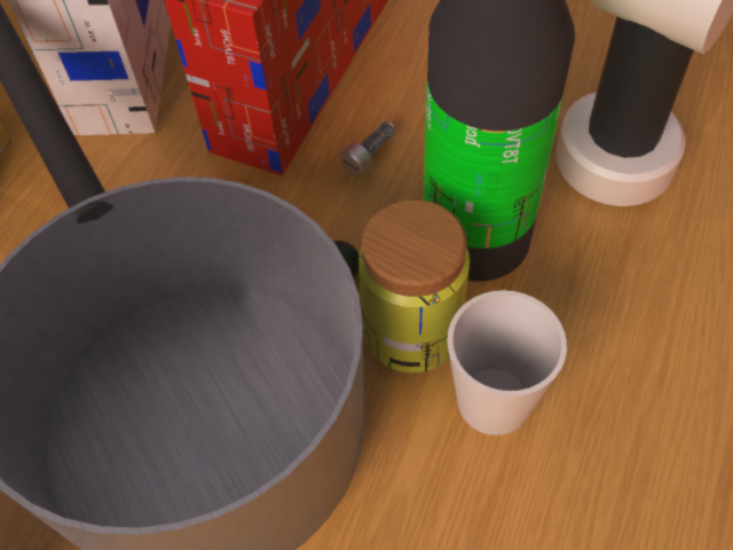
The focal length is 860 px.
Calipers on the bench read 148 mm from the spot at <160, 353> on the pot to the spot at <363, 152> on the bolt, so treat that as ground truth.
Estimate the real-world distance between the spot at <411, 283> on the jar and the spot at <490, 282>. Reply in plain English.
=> In the real scene, the spot at <411, 283> on the jar and the spot at <490, 282> are separated by 102 mm, point to point.
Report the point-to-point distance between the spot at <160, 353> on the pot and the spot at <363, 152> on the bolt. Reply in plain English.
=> The distance from the spot at <160, 353> on the pot to the spot at <363, 152> on the bolt is 148 mm.
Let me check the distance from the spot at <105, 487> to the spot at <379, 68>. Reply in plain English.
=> Between the spot at <105, 487> and the spot at <379, 68>, the distance is 283 mm.
